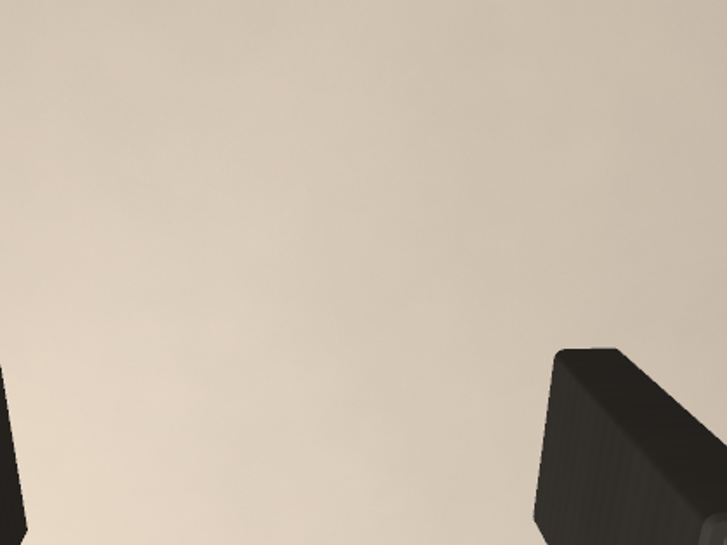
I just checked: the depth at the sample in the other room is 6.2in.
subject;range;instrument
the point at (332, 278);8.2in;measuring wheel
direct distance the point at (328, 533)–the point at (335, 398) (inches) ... 2.1
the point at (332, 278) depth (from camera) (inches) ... 8.2
